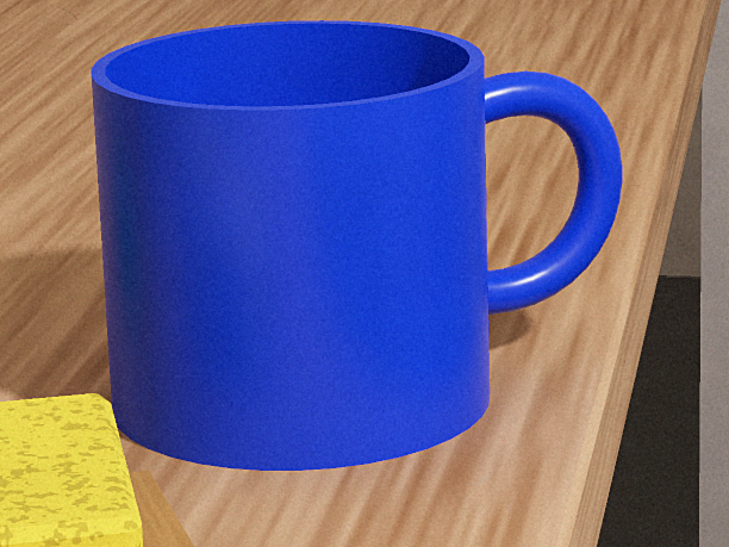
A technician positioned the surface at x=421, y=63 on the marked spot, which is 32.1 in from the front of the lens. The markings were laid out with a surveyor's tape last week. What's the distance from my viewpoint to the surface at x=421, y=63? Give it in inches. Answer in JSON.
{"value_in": 32.1}

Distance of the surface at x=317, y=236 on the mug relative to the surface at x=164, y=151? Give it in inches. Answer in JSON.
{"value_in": 2}

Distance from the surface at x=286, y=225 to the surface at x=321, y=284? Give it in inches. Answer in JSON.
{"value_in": 0.8}

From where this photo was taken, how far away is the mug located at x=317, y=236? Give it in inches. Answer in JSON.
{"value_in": 28.9}

